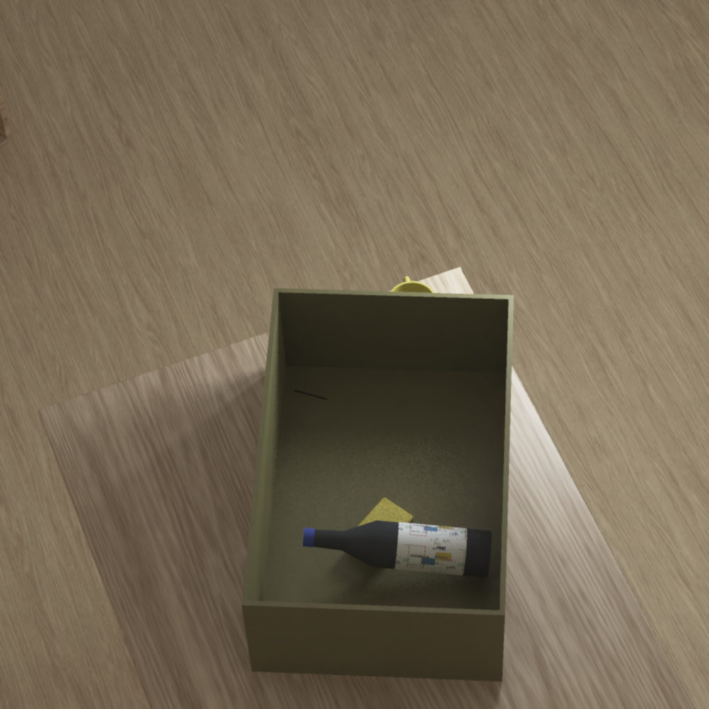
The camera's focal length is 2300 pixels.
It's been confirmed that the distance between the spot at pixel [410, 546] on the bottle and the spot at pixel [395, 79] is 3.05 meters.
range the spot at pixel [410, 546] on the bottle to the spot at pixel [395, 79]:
3.05 meters
